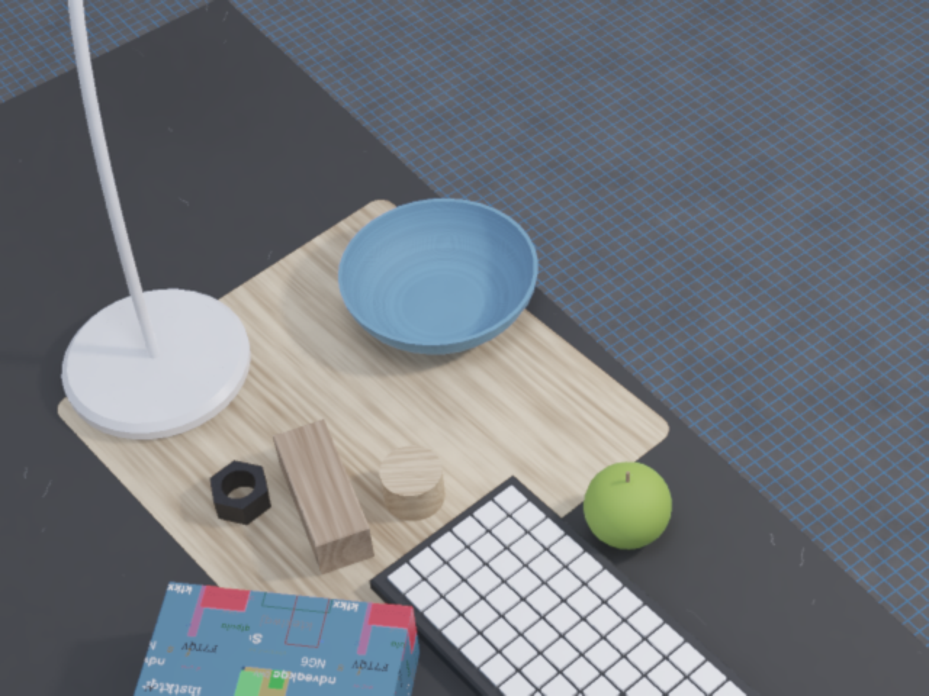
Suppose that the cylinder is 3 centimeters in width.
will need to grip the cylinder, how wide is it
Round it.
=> Using the given value, 3 centimeters.
